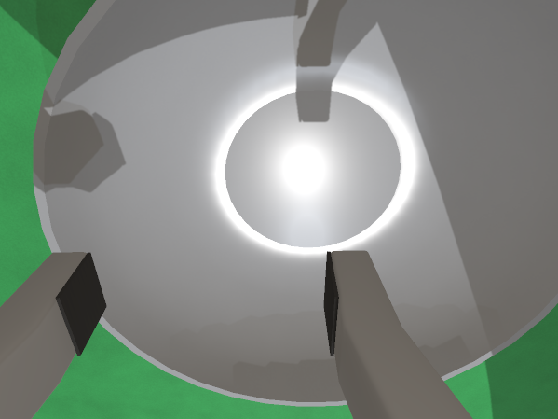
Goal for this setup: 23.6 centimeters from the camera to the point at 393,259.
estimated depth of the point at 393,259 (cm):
17.8
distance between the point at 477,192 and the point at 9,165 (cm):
18.9
